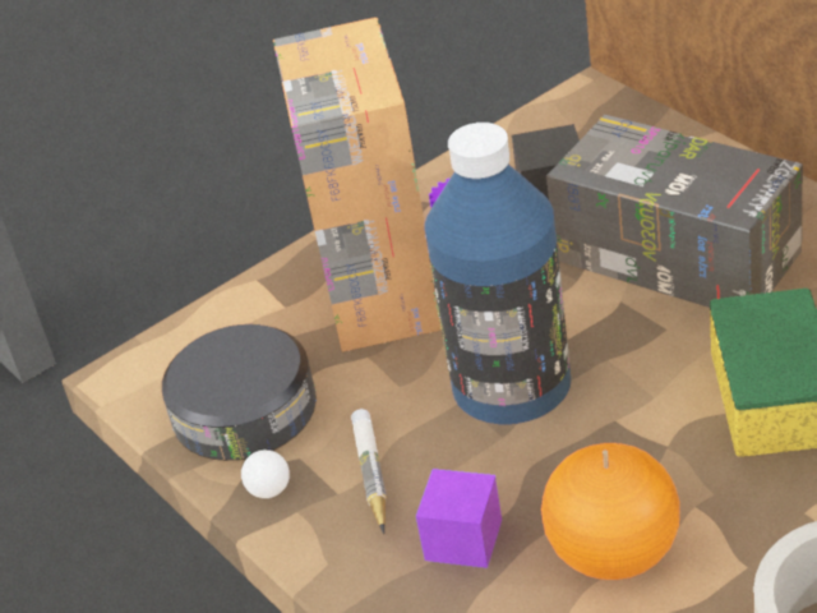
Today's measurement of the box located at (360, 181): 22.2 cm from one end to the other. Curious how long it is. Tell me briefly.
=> No need to estimate: it's 22.2 cm.
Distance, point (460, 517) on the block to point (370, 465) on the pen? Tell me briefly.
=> 10.3 cm
